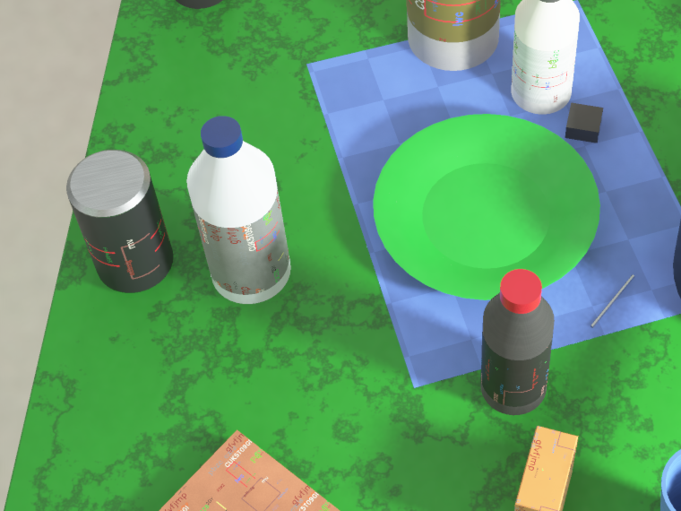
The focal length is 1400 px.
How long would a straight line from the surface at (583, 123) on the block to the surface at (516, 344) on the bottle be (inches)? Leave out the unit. 12
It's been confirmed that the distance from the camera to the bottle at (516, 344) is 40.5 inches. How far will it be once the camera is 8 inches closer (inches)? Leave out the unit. 32.5
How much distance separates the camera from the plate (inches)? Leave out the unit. 48.5
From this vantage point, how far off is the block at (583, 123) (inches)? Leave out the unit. 49.9
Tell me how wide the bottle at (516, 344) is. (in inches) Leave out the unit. 2
